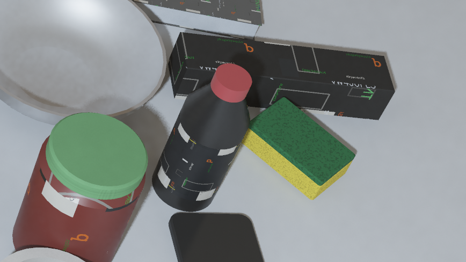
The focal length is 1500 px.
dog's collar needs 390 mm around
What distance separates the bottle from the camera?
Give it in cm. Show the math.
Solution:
Physical size ≈ 5.4 cm
Opposite edges: (175, 122), (236, 151)
Size in the image = sqrt((236 - 175)^2 + (151 - 122)^2) = 68 px
Distance = focal length * physical size / size in the image = 1500 * 5.4 / 68 = 119.1 cm
